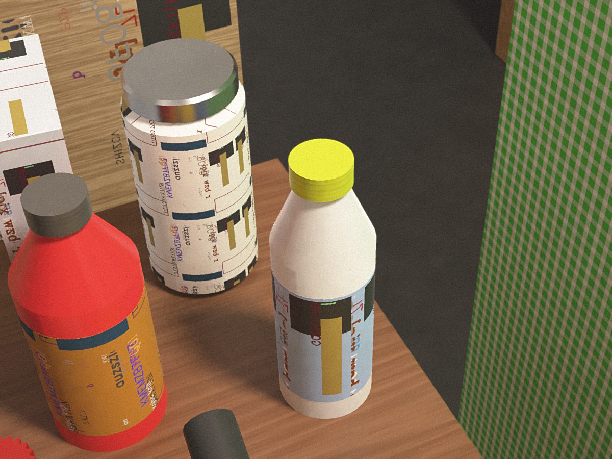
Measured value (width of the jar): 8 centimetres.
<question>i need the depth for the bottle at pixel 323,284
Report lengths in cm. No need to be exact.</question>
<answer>roughly 55 centimetres</answer>
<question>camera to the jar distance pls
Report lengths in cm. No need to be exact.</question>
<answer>roughly 63 centimetres</answer>
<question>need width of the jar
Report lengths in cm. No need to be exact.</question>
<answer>8 centimetres</answer>
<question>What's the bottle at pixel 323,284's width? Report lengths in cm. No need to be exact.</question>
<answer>roughly 6 centimetres</answer>
